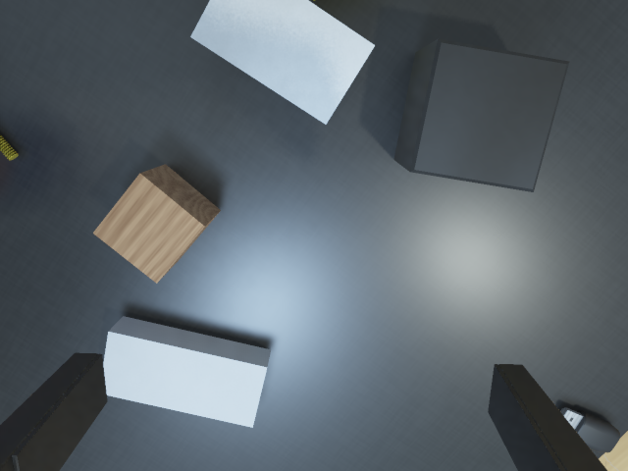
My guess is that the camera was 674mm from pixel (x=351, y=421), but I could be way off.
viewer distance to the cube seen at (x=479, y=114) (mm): 178
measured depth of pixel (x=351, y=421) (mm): 262
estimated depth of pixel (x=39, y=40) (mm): 219
